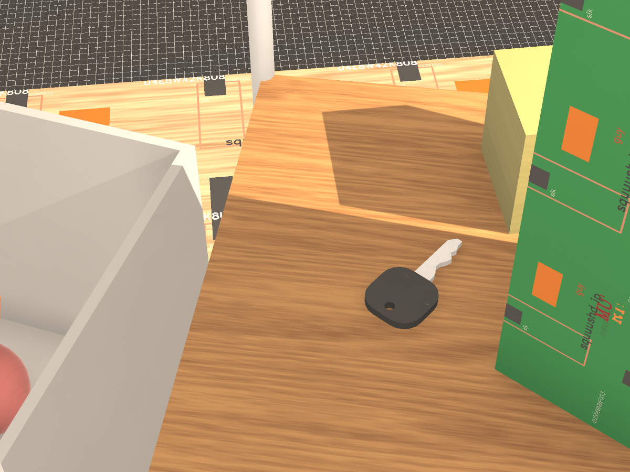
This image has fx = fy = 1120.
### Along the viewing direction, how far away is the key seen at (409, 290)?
Roughly 43.2 centimeters

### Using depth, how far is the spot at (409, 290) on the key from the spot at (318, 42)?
Roughly 188.5 centimeters

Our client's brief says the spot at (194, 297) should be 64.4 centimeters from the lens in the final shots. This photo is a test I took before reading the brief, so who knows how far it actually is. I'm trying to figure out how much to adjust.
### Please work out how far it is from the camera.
Roughly 70.2 centimeters

